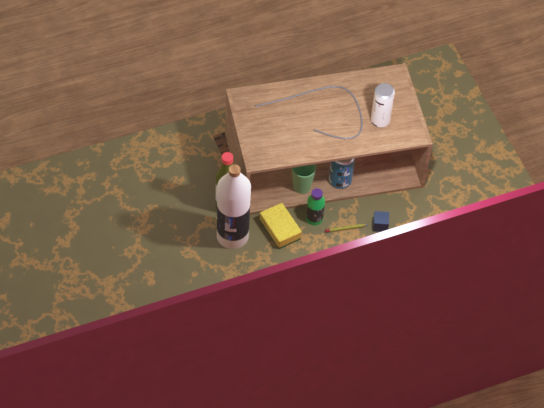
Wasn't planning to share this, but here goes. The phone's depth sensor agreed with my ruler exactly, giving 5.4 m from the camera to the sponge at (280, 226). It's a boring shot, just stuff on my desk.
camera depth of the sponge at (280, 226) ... 5.4 m
